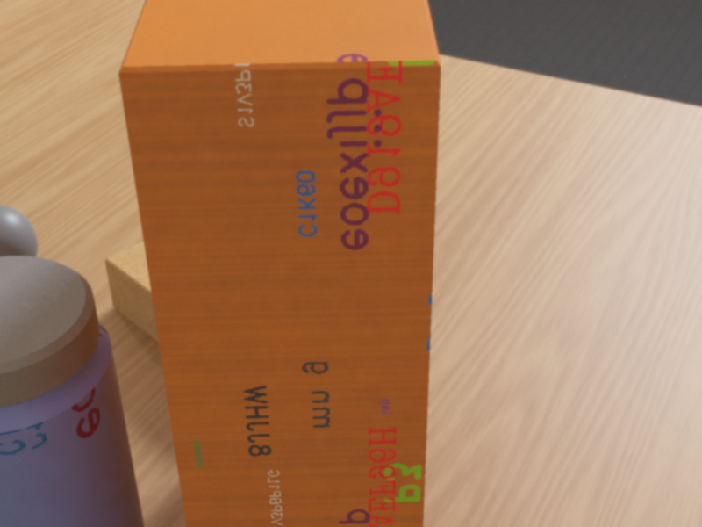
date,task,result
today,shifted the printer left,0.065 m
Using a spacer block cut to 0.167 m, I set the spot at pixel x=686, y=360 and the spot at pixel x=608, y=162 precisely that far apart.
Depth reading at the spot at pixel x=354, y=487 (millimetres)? 231 millimetres.
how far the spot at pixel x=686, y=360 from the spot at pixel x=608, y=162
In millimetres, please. No need to estimate: it's 167 millimetres.
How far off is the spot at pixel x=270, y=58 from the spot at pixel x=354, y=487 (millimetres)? 100 millimetres
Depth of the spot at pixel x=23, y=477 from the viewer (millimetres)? 285 millimetres from the camera.
